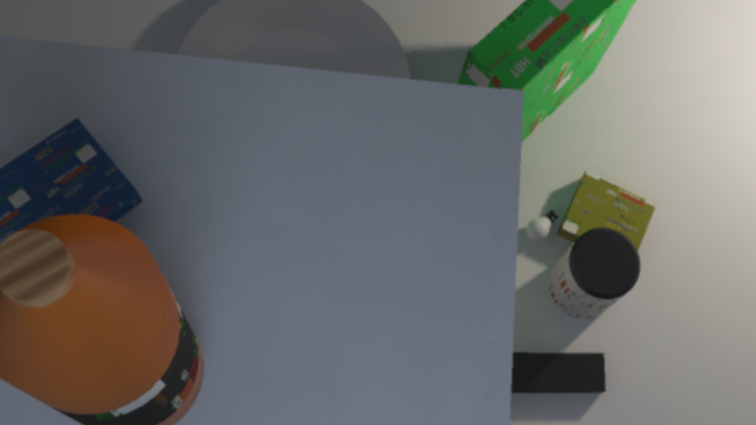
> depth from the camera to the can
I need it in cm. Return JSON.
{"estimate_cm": 112.1}
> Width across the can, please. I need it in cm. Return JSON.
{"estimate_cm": 6.9}
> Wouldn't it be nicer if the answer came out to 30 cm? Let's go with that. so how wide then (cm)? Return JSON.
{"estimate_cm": 6.9}
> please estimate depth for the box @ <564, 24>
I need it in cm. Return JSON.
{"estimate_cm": 101}
